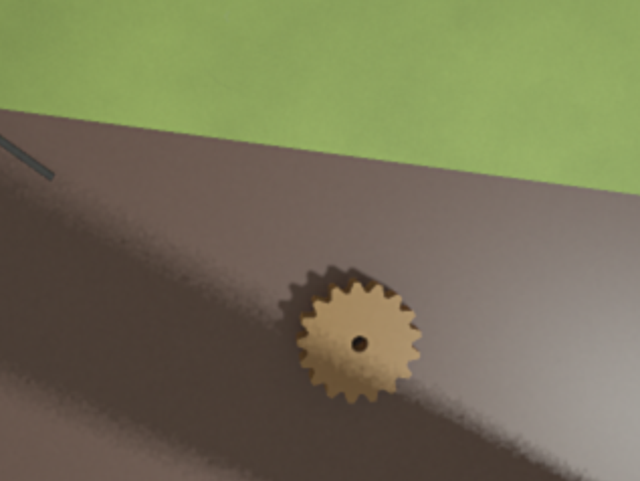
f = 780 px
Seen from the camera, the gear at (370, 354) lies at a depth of 30.4 cm.
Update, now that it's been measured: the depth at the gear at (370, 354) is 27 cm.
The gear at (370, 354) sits 27 cm from the camera.
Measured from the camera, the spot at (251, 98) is 26.6 cm away.
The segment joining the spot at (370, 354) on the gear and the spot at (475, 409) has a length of 4.8 cm.
